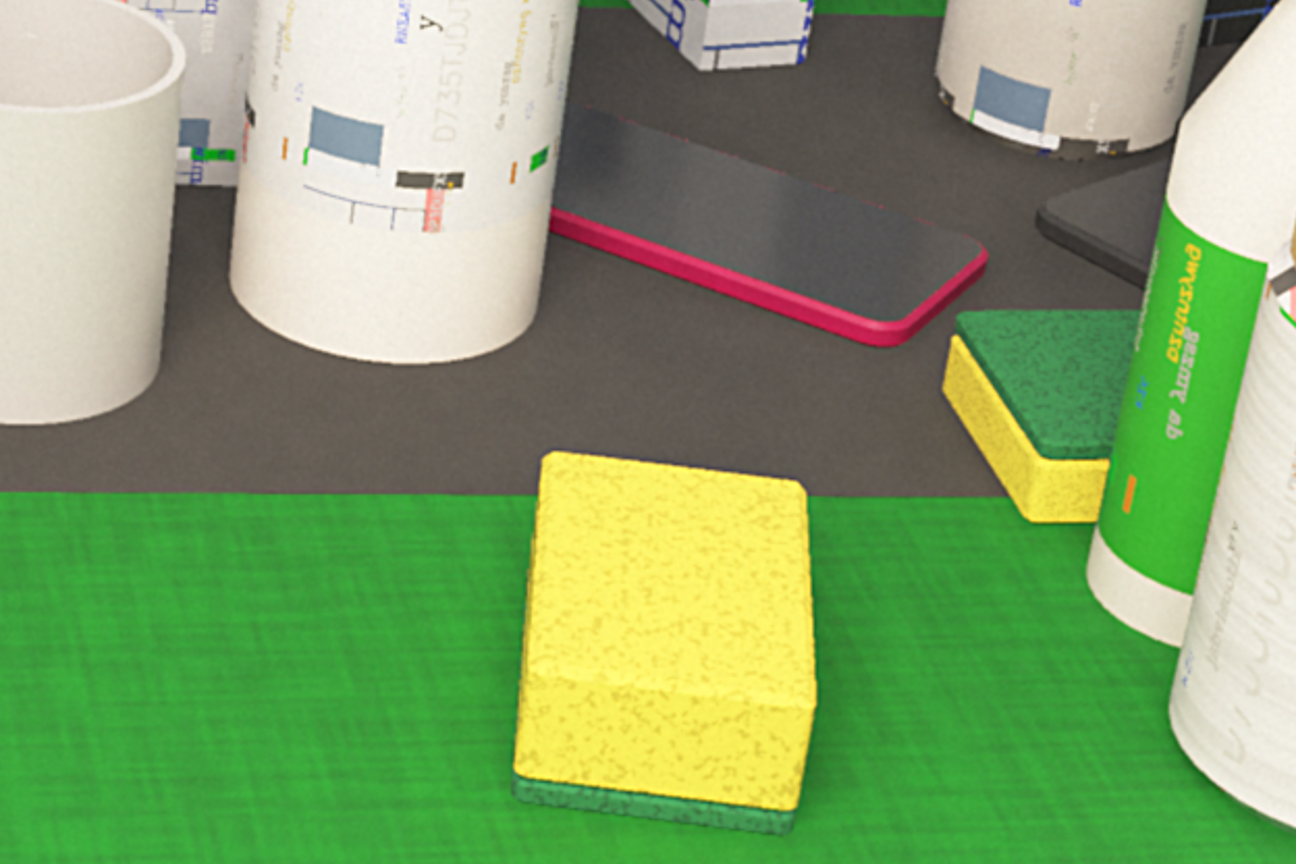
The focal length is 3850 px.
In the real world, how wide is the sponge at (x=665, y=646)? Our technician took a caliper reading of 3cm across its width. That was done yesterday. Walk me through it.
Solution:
Real span = 3.0 cm (as stated)
There's nothing to calculate: the width is 3.0 cm.
